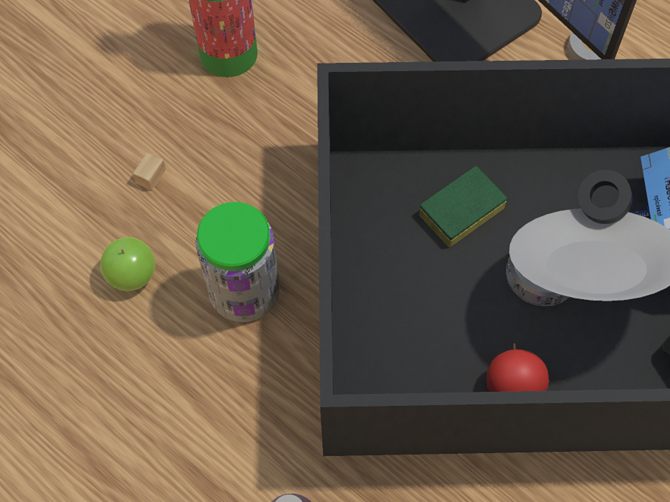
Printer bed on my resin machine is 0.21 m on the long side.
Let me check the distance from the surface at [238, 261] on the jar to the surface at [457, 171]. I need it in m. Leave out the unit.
0.35
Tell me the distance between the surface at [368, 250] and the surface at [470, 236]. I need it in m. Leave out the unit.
0.12
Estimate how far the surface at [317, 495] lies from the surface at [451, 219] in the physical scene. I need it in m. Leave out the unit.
0.36
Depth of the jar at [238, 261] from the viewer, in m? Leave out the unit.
1.11
